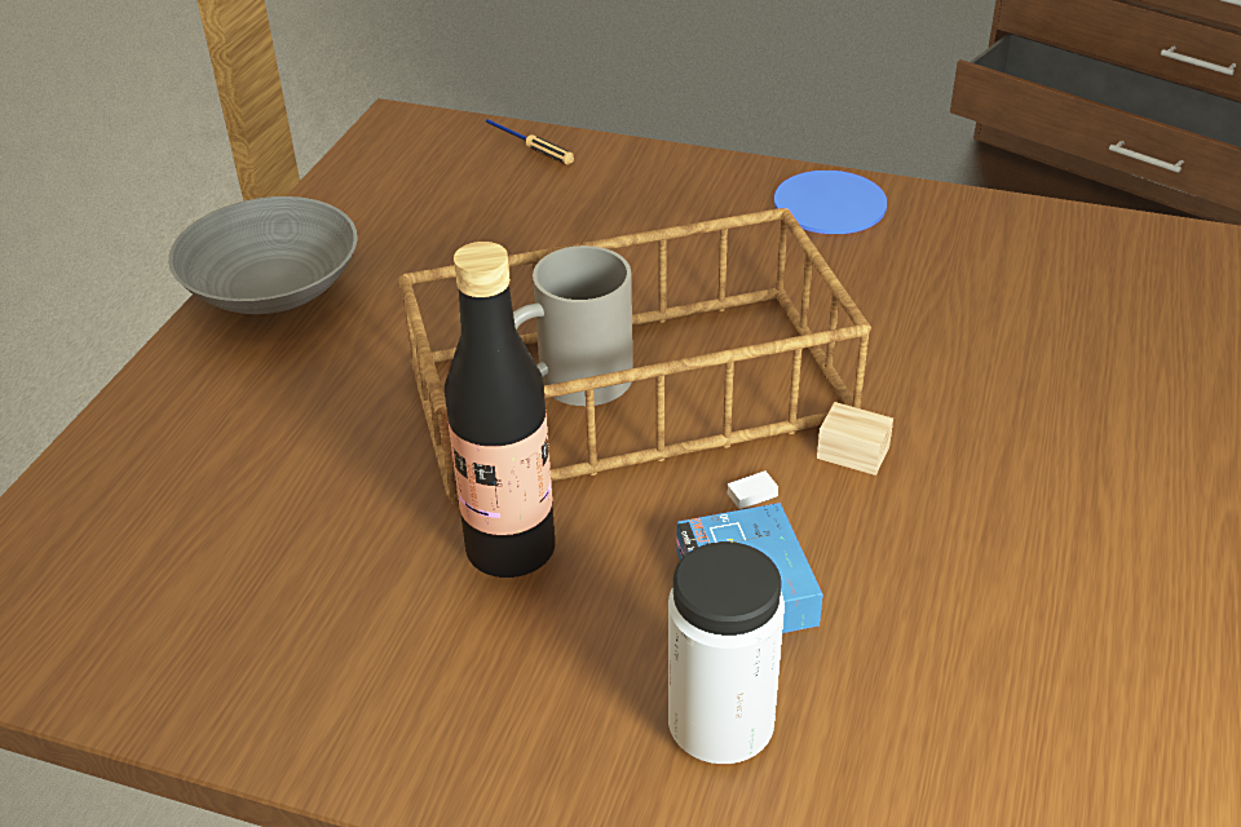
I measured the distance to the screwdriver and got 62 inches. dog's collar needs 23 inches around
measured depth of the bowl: 56 inches
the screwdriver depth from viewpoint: 62 inches
